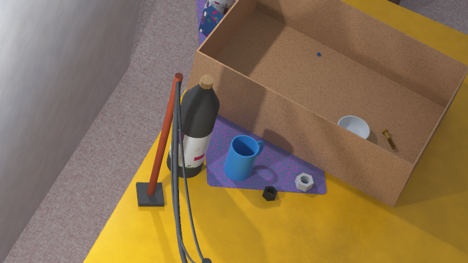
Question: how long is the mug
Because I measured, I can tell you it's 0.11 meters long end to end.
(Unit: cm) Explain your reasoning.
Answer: True size = 11.0 cm (your figure)
Answer: 11.0 cm
